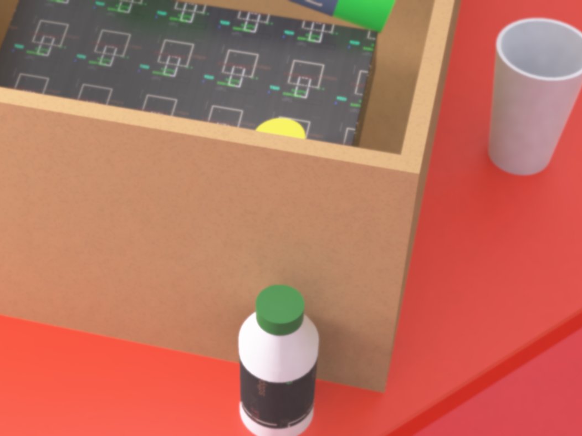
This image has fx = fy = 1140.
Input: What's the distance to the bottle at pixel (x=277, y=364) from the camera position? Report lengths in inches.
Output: 27.8in
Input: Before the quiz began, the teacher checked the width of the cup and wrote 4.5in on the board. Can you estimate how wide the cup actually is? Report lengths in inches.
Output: 4.5in
